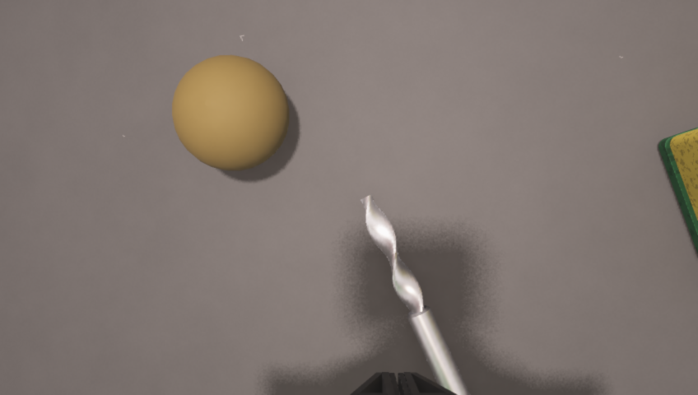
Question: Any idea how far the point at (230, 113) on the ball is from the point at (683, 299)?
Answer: The vector from the point at (230, 113) on the ball to the point at (683, 299) has a length of 6.6 inches.

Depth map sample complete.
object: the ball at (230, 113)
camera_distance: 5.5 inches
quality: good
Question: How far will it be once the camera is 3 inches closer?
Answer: Going by the figure you gave, it's 2.5 inches.

